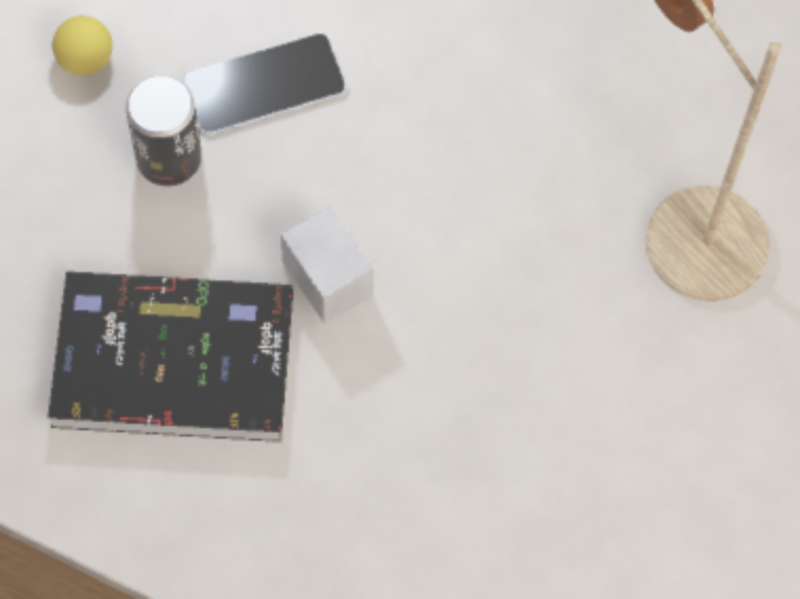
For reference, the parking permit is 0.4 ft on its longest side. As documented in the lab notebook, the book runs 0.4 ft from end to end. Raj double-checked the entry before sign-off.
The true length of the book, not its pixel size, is 0.4 ft.
